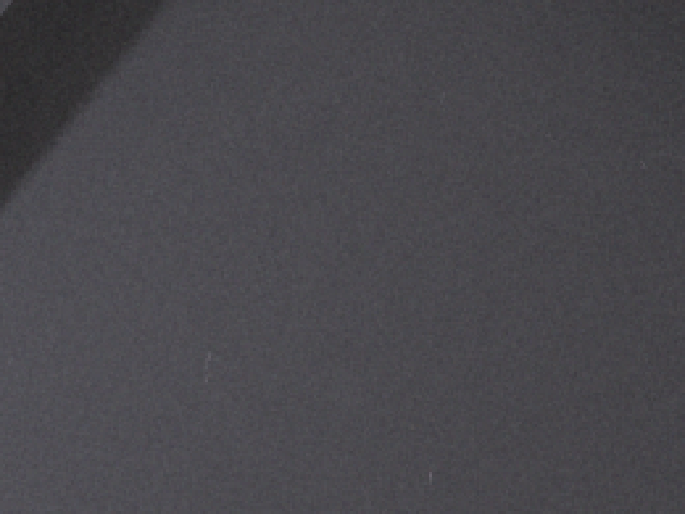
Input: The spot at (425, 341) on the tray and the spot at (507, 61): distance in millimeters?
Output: 50 mm
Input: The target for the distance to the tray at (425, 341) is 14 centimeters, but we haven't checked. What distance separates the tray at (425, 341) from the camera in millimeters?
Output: 209 mm
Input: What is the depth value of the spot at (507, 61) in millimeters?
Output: 204 mm
